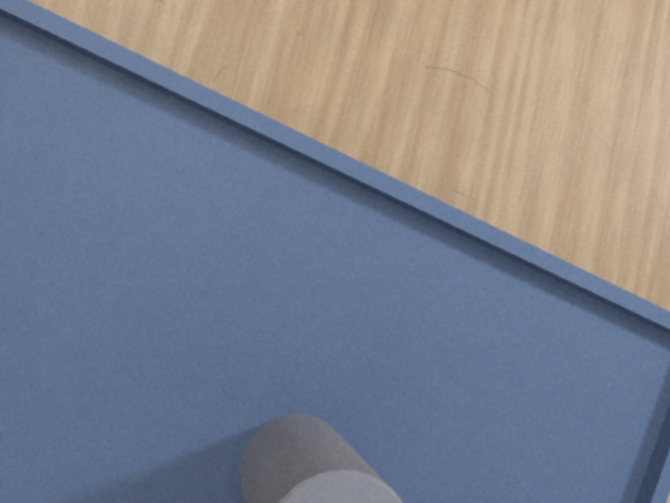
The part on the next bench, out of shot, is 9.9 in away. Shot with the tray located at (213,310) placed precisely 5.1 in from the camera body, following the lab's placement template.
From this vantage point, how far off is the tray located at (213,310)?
Depth: 5.1 in.
